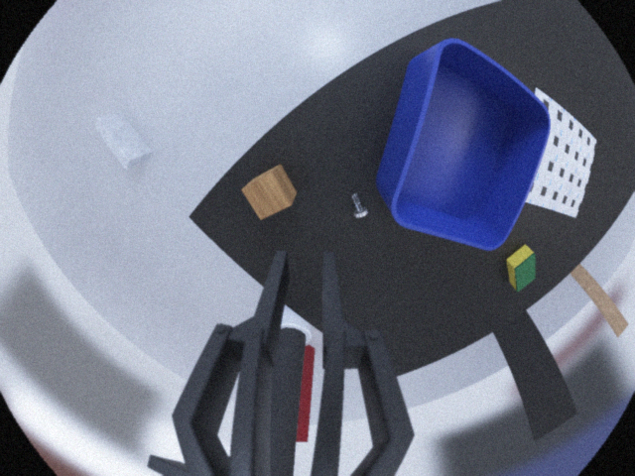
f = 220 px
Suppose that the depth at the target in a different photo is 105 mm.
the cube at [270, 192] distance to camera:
256 mm
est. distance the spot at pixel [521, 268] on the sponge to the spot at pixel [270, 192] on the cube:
489 mm
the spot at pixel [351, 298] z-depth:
408 mm
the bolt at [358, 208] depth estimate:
297 mm
